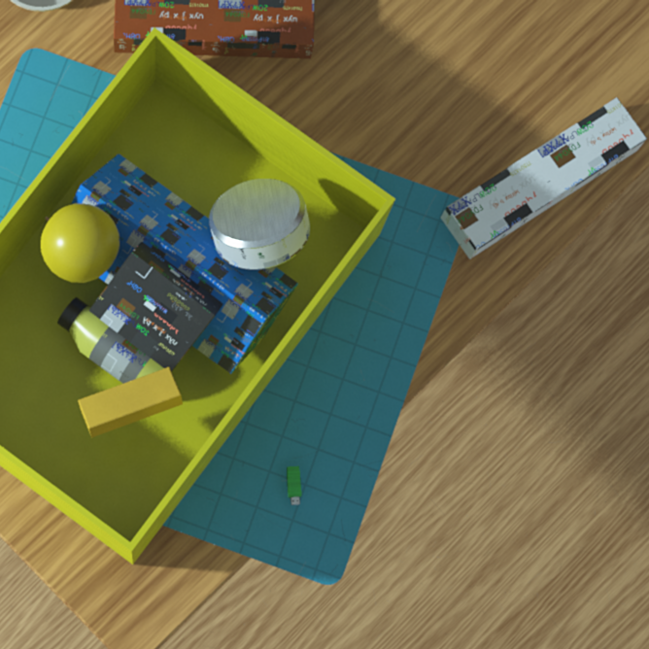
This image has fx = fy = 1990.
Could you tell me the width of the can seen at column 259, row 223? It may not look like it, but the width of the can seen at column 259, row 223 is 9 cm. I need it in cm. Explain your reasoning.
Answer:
Real span ≈ 9.0 cm (given)
So the width is 9.0 cm.
